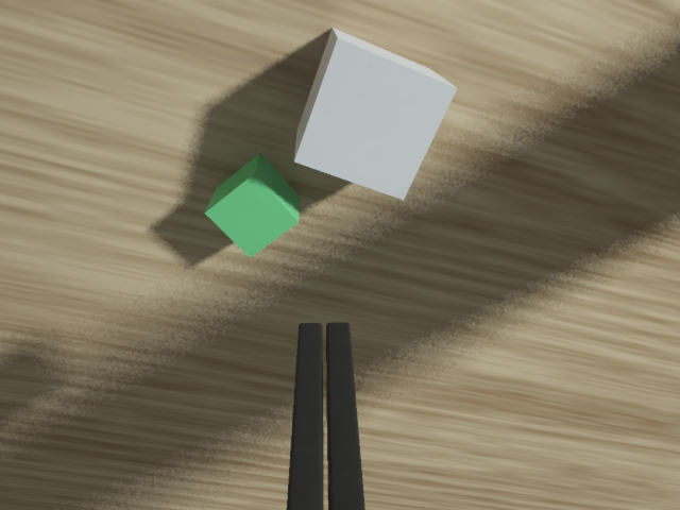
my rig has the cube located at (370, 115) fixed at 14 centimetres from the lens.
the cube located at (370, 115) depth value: 14 centimetres.
